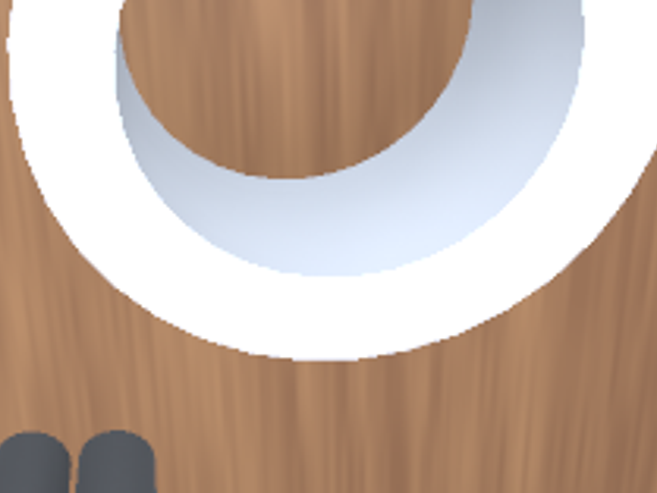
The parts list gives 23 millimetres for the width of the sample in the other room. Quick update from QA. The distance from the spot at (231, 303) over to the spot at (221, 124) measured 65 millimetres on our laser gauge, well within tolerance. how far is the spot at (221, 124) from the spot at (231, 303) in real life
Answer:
65 millimetres
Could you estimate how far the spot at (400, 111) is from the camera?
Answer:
249 millimetres
